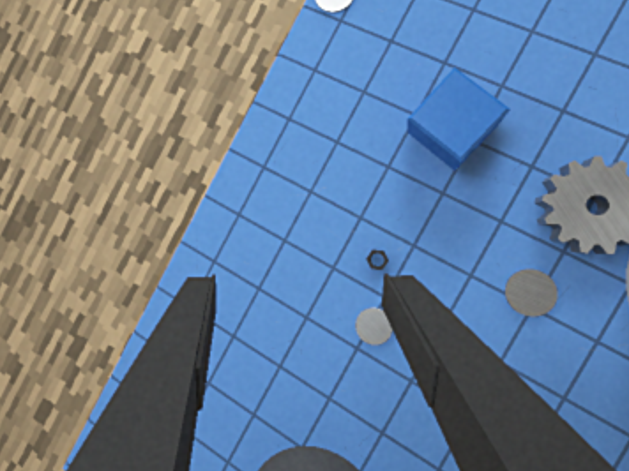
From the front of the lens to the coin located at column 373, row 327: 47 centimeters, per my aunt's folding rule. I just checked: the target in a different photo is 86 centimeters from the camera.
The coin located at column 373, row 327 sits 47 centimeters from the camera.
